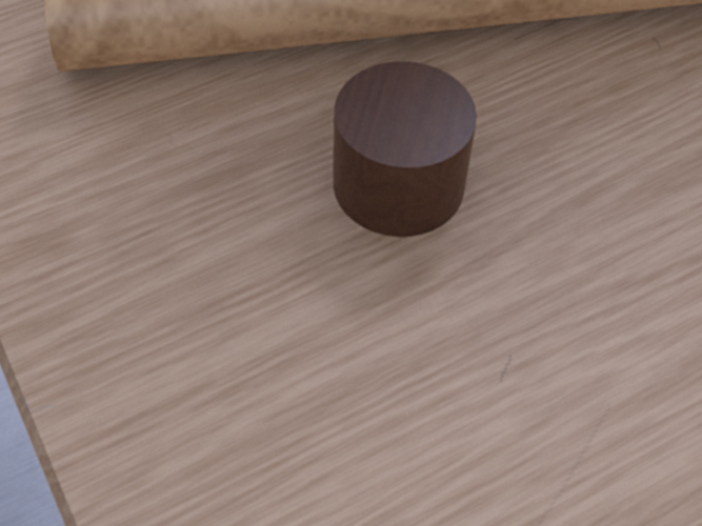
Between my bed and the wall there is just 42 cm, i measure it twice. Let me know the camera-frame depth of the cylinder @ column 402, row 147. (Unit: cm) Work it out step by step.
Real size ≈ 2.9 cm
Edges: (334, 147), (471, 150)
Apparent size = √((471 - 334)² + (150 - 147)²) = 137 px
Focal length ≈ 1080 px
Distance = focal length · real size / apparent size = 1080 · 2.9 / 137 = 22.9 cm
